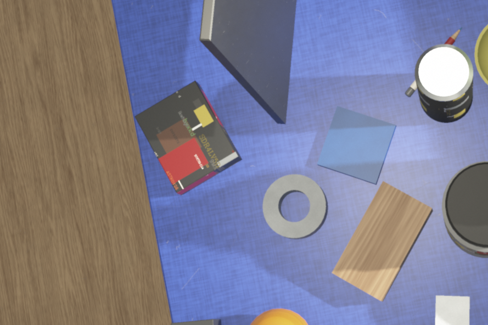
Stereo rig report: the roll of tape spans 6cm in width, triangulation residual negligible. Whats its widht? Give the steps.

Physical size = 6.0 cm (as stated)
No estimate is needed, so the answer is 6.0 cm.
